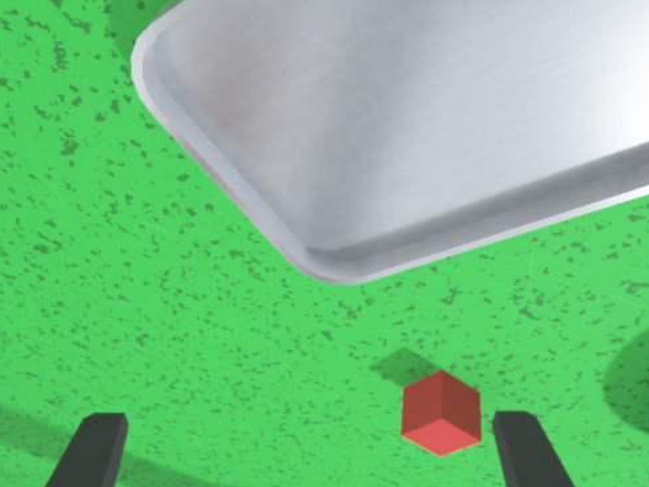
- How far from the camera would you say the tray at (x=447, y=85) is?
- approx. 17.3 centimetres
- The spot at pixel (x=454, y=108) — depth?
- approx. 17.7 centimetres
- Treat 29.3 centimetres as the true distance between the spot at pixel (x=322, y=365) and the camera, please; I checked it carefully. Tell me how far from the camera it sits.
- 29.3 centimetres
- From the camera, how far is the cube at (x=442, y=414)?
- approx. 26.3 centimetres
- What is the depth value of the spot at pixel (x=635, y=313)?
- approx. 23.3 centimetres
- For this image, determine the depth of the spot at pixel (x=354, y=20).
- approx. 16.3 centimetres
